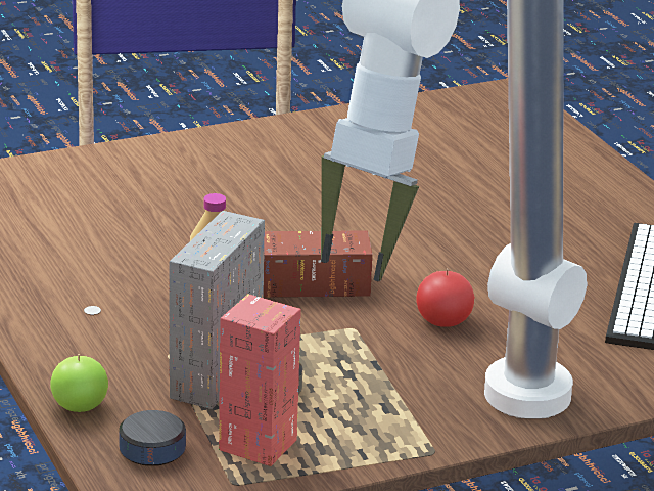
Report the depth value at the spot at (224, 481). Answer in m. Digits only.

2.76

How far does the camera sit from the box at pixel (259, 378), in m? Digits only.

2.73

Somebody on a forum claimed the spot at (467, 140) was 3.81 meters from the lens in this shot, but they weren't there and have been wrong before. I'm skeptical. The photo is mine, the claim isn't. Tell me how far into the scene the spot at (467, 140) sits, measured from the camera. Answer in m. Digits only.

3.66

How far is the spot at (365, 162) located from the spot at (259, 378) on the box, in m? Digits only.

0.4

